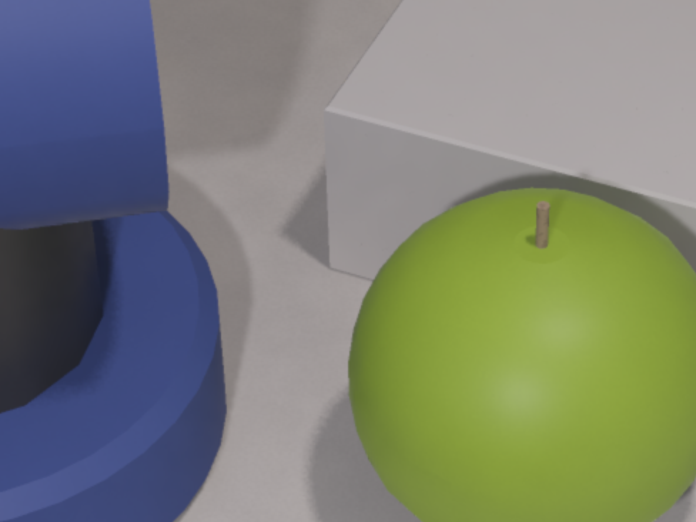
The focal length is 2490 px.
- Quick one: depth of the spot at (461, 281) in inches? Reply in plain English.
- The spot at (461, 281) sits about 19.1 inches away.
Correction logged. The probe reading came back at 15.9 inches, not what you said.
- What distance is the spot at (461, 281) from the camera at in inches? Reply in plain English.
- It's 15.9 inches away.
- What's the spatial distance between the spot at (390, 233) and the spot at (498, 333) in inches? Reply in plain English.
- I get 3.3 inches.
